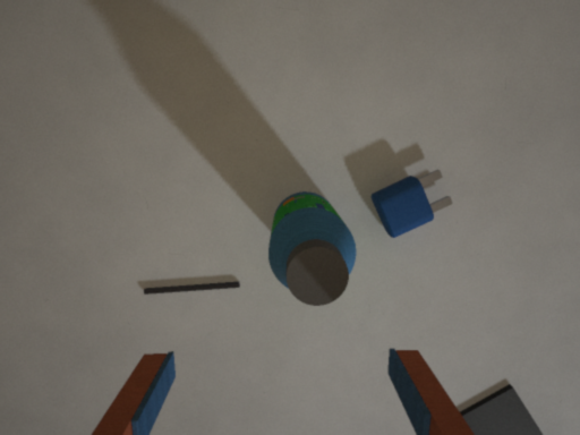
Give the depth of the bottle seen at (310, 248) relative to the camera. It's about 15.8 cm away.
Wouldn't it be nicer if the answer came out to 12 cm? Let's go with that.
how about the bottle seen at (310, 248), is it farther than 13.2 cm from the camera yes
